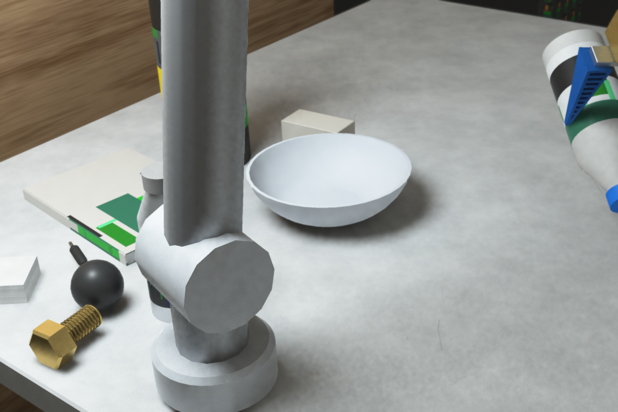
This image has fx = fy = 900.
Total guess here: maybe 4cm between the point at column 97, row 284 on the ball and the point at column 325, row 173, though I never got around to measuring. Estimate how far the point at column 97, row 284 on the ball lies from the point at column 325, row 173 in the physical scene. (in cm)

Roughly 28.8cm.

